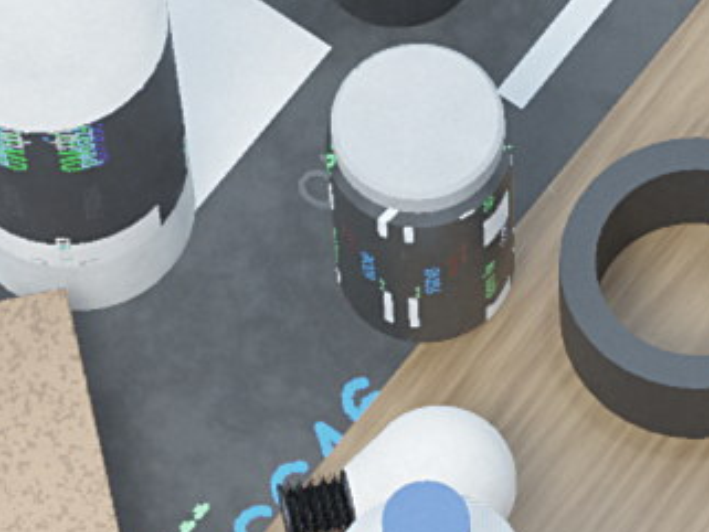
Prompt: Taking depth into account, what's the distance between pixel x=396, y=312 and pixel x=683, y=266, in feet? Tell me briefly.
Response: About 0.4 ft apart.

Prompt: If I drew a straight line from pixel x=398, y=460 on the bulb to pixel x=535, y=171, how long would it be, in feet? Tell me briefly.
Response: ~0.5 ft

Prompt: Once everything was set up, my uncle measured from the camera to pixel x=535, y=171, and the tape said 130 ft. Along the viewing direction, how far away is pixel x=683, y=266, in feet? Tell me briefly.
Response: About 6.9 ft.

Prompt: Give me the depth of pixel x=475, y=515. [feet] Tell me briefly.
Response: Looks like 6.2 ft.

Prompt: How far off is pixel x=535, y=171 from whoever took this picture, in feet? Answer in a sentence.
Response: 130 ft can't be right. It looks like about 6.9 ft.

